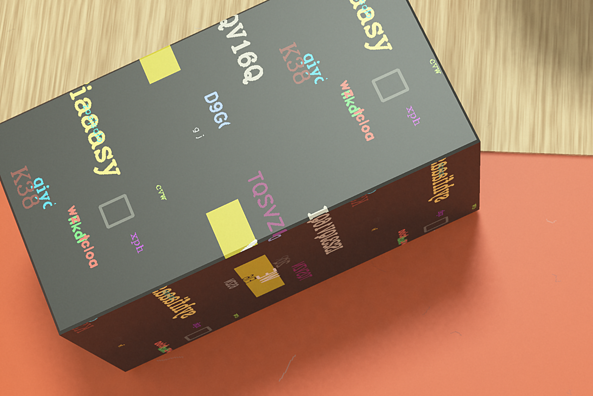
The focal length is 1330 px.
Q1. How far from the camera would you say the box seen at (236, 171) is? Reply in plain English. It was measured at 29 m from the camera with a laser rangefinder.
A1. Roughly 0.376 m. The 29 m figure must have the wrong number or unit.

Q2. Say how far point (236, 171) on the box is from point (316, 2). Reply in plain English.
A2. About 0.055 m, straight-line.

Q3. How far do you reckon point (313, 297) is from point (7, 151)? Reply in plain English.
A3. 0.115 m or so.

